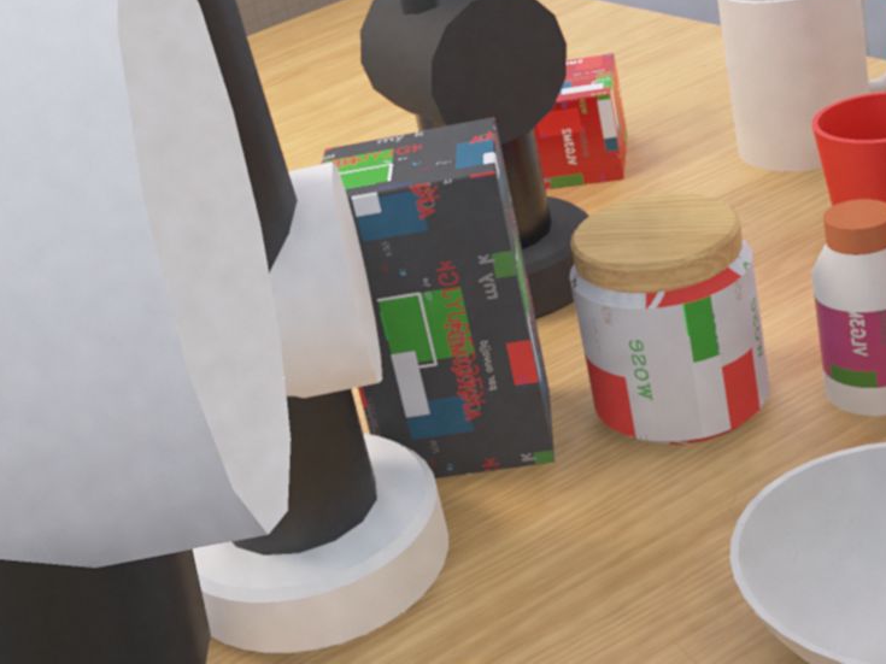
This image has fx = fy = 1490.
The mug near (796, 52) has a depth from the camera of 90.6 cm.
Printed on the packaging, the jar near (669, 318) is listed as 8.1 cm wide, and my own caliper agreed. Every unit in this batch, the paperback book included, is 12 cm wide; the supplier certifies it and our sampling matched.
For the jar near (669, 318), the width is 8.1 cm.
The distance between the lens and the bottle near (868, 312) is 66.5 cm.
